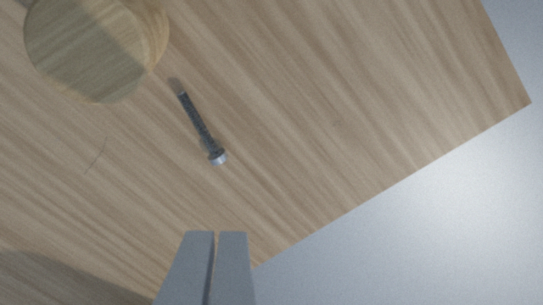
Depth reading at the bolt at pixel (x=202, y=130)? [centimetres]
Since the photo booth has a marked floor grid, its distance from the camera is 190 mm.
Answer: 19 centimeters
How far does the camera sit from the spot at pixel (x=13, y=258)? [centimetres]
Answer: 23.9 centimeters
